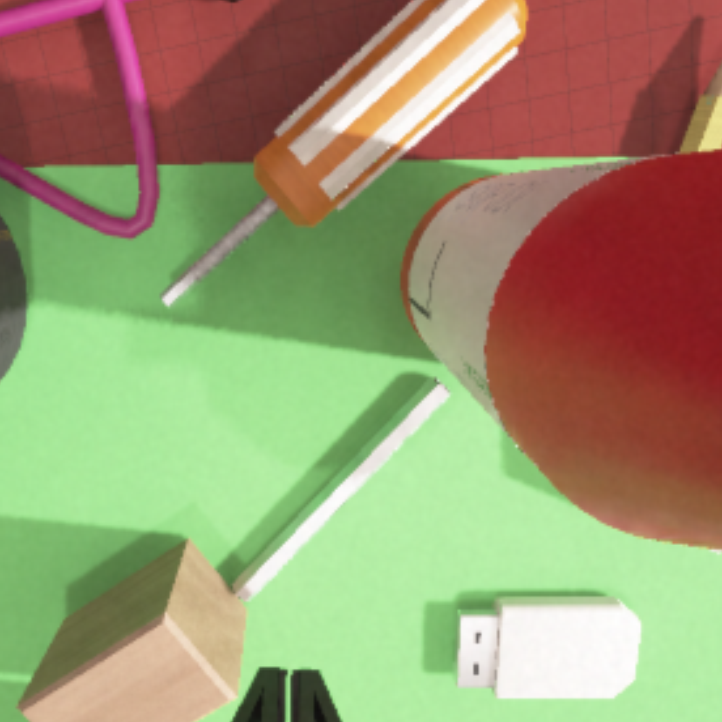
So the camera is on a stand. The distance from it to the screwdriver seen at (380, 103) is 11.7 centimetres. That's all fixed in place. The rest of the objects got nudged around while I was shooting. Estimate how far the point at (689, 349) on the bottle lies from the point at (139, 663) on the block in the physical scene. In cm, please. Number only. 10.5
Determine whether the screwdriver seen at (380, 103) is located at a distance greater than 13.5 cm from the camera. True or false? False
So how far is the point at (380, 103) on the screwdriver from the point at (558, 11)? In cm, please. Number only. 4
